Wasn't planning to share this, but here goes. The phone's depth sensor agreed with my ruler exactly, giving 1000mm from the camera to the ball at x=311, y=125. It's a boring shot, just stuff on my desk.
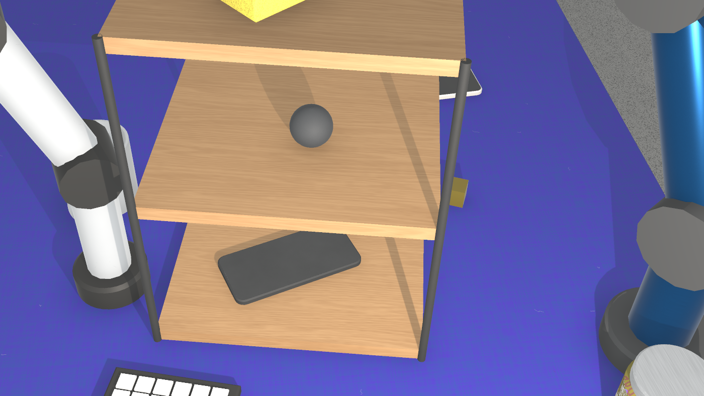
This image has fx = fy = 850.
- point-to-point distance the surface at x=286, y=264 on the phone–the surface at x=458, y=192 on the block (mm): 296
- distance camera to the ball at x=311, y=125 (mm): 1000
